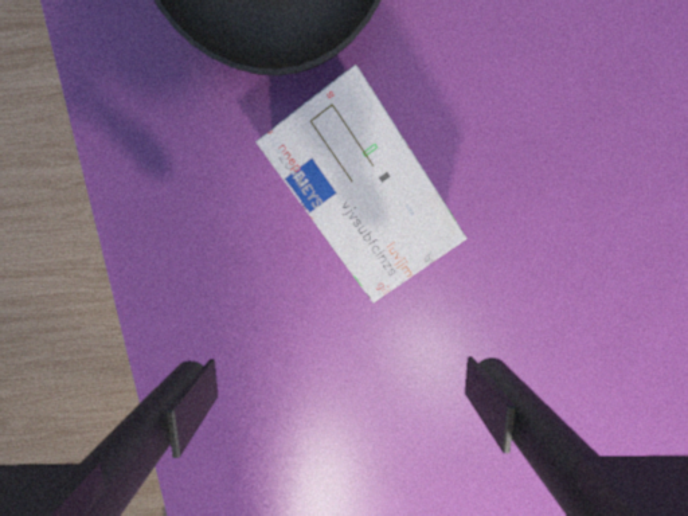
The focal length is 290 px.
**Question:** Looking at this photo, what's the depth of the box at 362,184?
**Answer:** About 17.4 cm.

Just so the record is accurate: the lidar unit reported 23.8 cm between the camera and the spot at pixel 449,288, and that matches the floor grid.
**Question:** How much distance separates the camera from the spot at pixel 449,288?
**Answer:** 23.8 cm.

